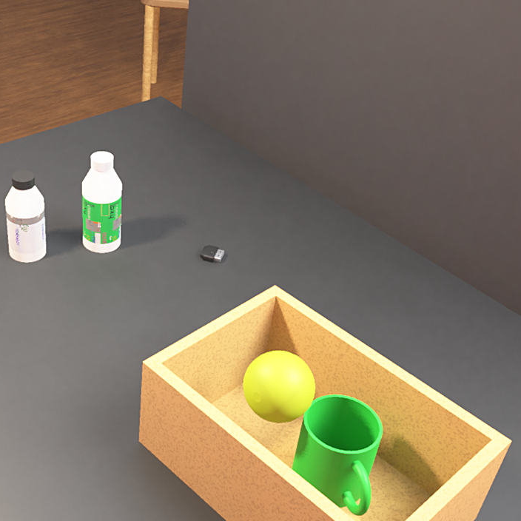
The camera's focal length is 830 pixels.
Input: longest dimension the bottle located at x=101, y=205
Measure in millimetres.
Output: About 145 mm.
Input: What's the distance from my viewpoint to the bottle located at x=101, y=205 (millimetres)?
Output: About 1132 mm.
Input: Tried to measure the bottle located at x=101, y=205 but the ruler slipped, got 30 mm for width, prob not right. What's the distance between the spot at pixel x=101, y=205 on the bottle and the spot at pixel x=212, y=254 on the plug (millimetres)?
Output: About 172 mm.
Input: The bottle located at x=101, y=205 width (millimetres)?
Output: About 52 mm.
